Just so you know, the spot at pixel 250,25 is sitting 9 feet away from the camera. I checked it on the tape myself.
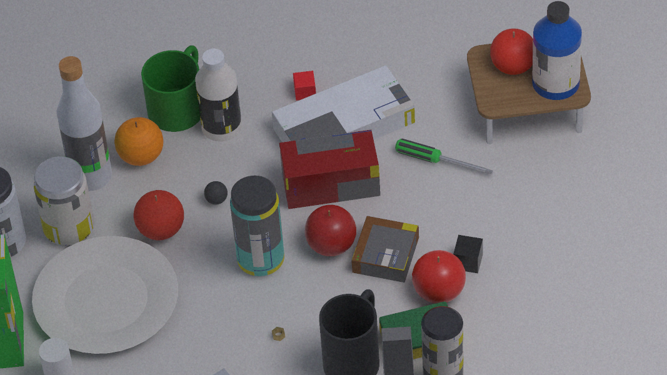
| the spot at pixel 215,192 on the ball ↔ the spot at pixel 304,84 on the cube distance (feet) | 0.5 |
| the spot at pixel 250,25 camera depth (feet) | 9 |
